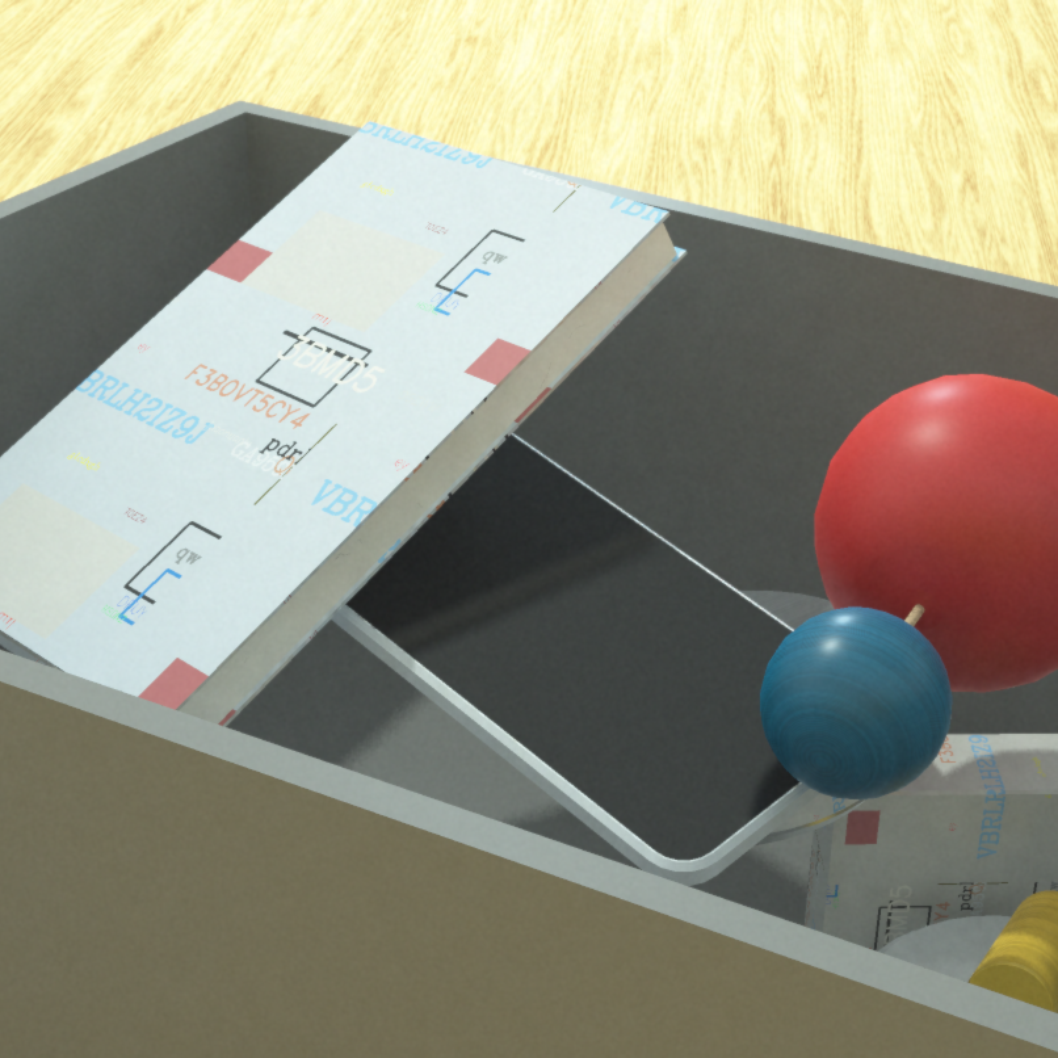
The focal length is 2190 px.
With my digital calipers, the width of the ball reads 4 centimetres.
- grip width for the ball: 4 centimetres.
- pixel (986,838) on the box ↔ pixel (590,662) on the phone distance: 12 centimetres.
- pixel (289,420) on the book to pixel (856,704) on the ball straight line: 17 centimetres.
